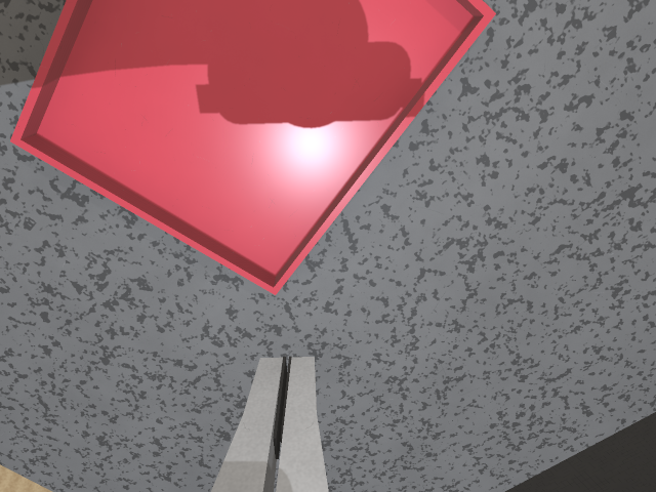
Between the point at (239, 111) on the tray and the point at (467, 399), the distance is 32.4 cm.
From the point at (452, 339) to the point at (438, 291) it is 5.3 cm.
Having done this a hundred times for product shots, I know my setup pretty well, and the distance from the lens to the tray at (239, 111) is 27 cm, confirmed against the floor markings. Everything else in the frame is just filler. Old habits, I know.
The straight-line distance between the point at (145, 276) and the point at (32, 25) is 17.6 cm.
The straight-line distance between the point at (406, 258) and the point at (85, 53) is 25.3 cm.
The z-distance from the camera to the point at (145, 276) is 32.5 cm.
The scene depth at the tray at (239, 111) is 27 cm.
